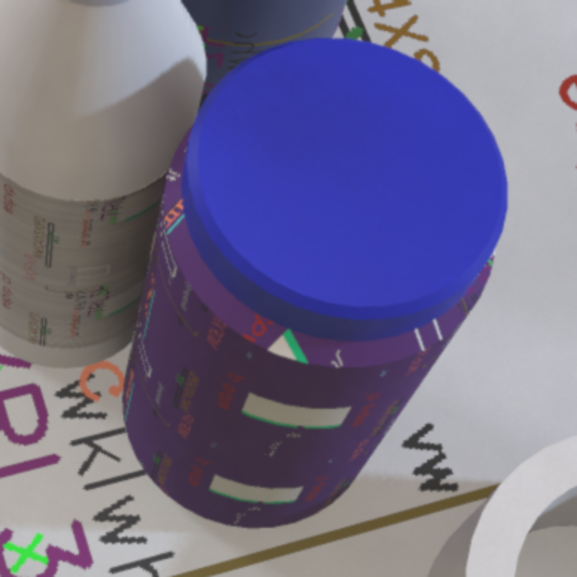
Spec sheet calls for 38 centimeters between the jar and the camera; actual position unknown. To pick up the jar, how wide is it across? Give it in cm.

7.3 centimeters

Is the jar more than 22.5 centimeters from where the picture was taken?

yes

